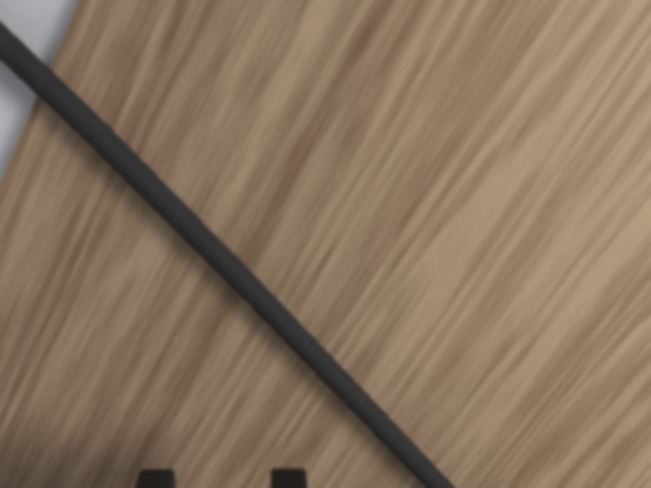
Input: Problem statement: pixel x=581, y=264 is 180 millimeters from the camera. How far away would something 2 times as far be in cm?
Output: 36
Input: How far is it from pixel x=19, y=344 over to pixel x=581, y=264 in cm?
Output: 16.4
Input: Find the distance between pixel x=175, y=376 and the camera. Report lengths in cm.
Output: 17.6
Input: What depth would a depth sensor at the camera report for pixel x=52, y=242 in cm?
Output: 15.8
